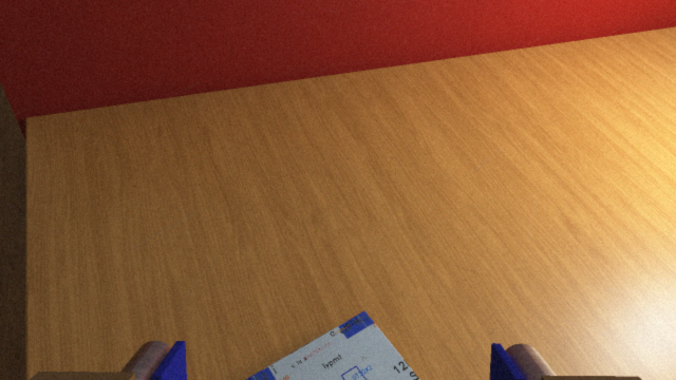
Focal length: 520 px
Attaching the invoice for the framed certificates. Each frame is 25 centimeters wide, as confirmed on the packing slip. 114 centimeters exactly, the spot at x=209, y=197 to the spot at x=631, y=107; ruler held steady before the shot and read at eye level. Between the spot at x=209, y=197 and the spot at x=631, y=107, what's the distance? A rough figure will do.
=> 114 centimeters
